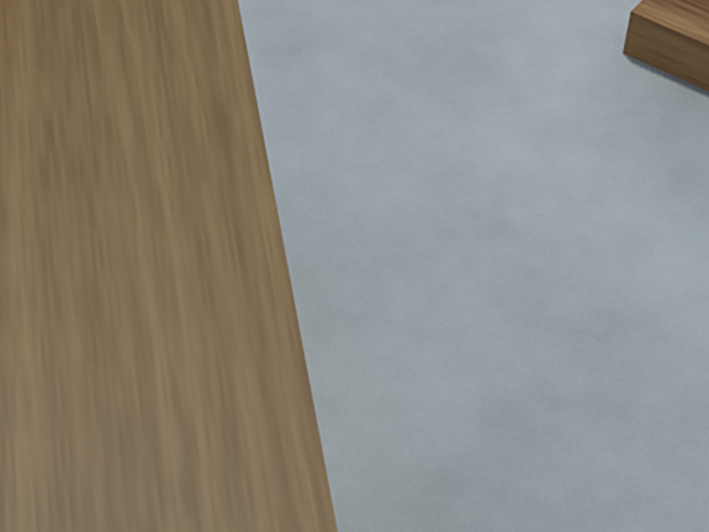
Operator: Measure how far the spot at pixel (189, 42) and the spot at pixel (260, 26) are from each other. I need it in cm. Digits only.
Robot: 34.1
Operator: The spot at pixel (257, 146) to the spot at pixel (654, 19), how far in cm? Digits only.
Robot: 37.6
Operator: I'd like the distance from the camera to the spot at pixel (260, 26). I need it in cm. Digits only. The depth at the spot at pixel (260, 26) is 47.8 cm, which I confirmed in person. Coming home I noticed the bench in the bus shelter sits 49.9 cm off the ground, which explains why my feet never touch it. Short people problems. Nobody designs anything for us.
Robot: 47.8
